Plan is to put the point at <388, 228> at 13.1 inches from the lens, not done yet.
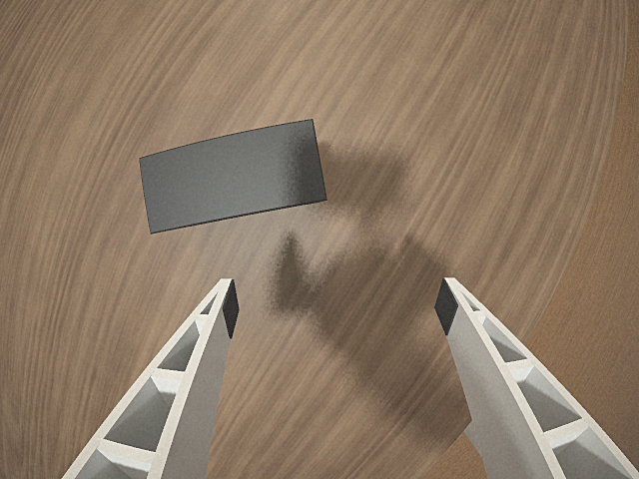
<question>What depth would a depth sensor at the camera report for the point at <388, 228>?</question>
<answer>Roughly 10.2 inches.</answer>
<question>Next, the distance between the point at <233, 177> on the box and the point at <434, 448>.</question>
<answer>Roughly 13.3 inches.</answer>
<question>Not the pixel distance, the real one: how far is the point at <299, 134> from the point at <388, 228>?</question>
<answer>Roughly 5.2 inches.</answer>
